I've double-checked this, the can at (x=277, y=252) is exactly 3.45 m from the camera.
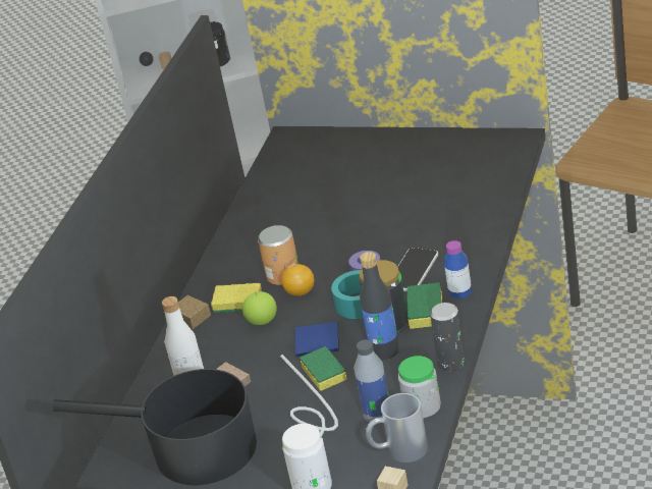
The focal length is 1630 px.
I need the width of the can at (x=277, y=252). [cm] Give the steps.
Depth = 345.0 cm (your figure)
Opposite edges: (262, 258), (295, 251)
Size in pixels = √((295 − 262)² + (258 − 251)²) = 34 px
True size = depth × size in pixels / focal length = 345.0 × 34 / 1630 = 7.2 cm
